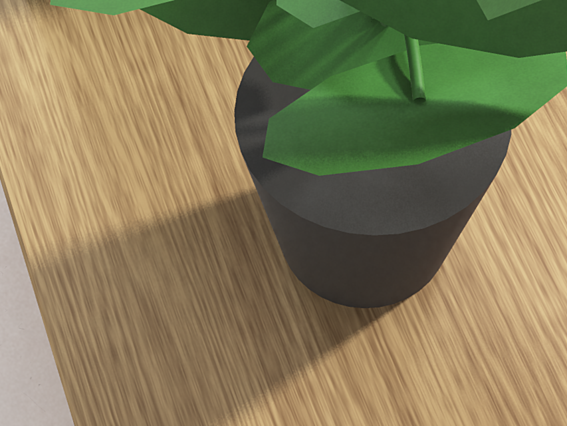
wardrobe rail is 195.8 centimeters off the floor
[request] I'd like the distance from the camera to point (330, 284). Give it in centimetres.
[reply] Seen from the camera, point (330, 284) lies at a depth of 65.3 cm.
